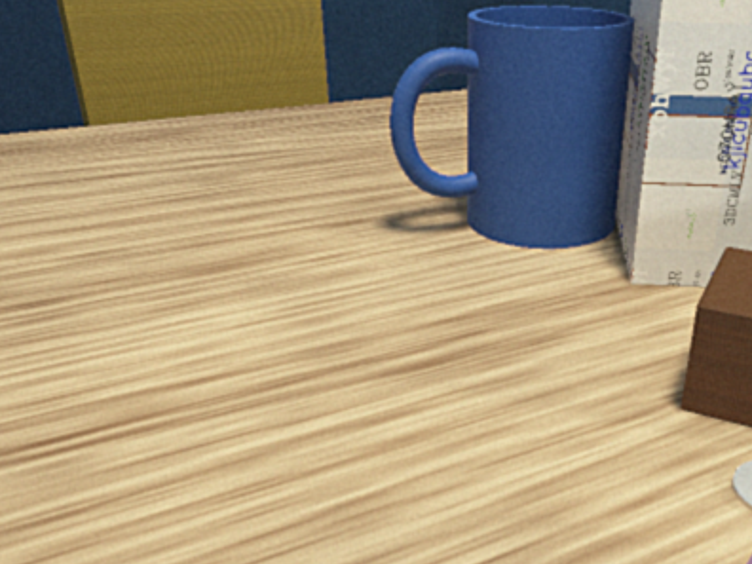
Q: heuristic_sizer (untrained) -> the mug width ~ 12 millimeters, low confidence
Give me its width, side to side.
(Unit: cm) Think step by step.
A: Distance ≈ 33.1 cm
Opposite edges: (390, 112), (624, 134)
Size in the image = sqrt((624 - 390)^2 + (134 - 112)^2) = 235 px
Focal length ≈ 800 px
Actual size = distance * size in the image / focal length = 33.1 * 235 / 800 = 9.7 cm
